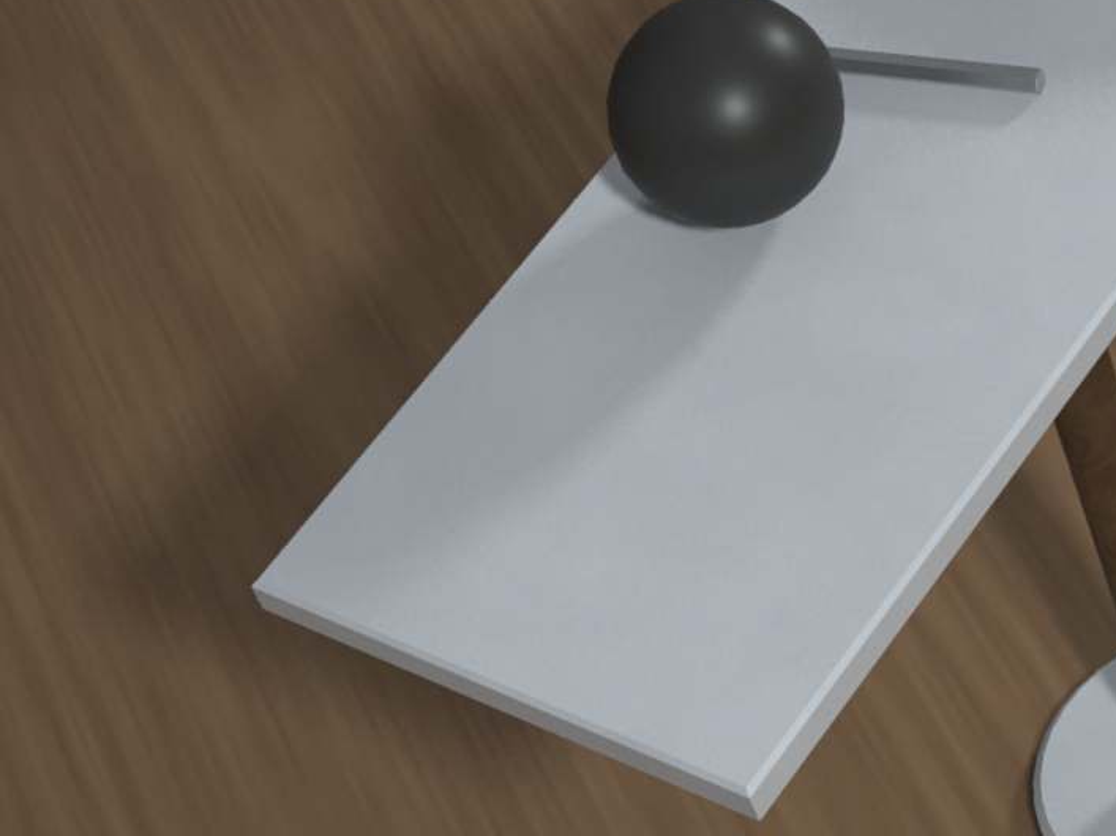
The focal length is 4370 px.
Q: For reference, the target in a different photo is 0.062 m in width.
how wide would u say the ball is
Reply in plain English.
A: Width-wise, the ball comes in at 0.039 m.
